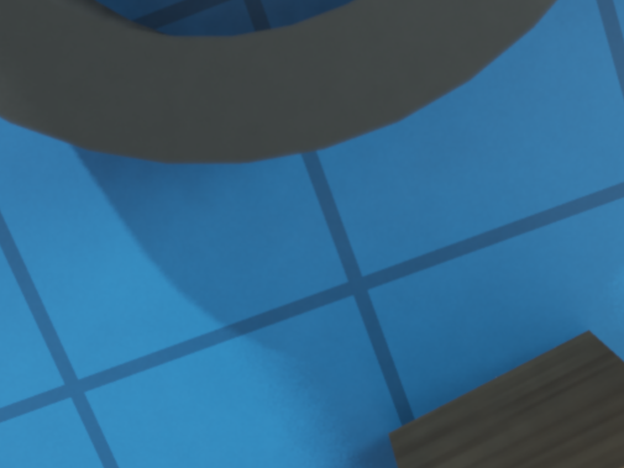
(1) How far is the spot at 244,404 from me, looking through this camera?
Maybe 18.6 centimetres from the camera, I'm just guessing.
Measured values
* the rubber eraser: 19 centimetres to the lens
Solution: About 15.4 centimetres.
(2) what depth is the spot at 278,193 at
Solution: About 14.6 centimetres.
